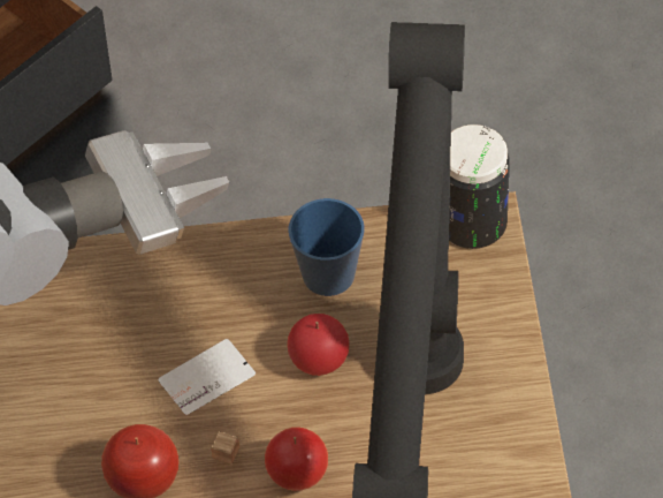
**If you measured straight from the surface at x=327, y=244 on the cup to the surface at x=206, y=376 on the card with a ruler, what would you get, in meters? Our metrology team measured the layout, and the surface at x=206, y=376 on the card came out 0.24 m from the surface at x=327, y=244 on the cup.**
0.24 m.

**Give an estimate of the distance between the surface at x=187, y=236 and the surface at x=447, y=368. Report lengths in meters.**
Approximately 0.41 m.

